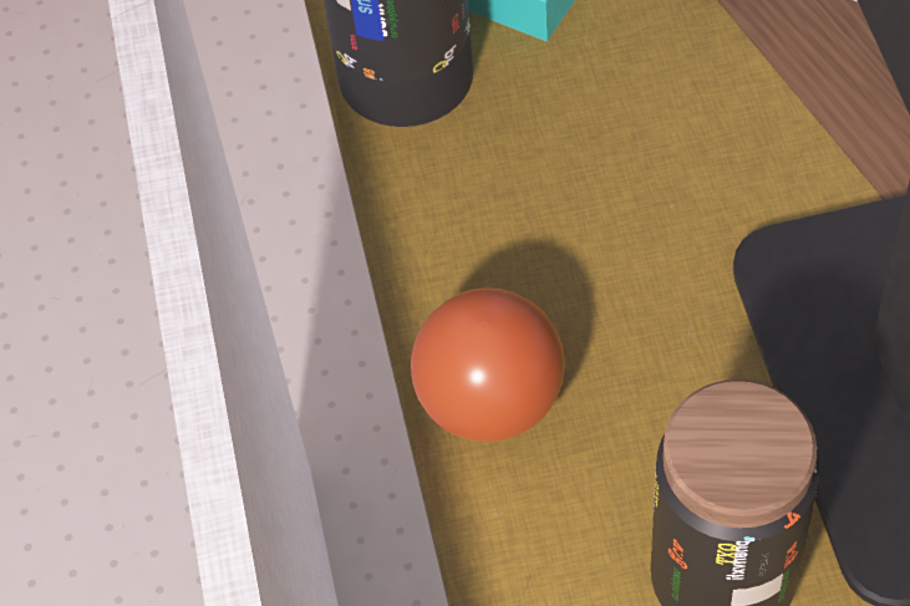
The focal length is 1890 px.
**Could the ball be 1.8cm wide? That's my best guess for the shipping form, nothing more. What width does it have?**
7.2cm

